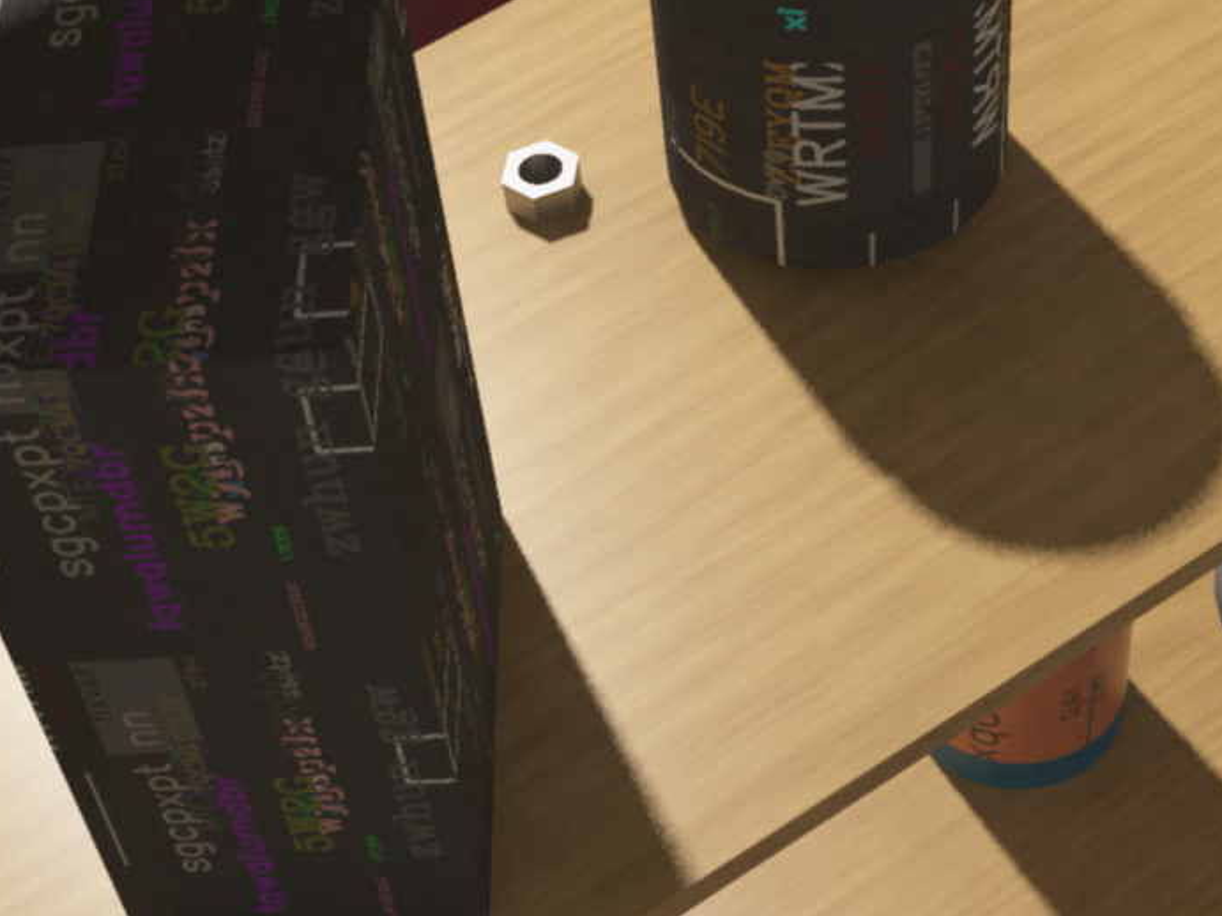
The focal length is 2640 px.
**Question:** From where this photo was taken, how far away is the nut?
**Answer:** 23.7 inches or so.

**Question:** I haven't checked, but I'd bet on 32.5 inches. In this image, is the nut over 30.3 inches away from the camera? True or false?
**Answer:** False.

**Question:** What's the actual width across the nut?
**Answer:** Somewhere near 0.7 inches.

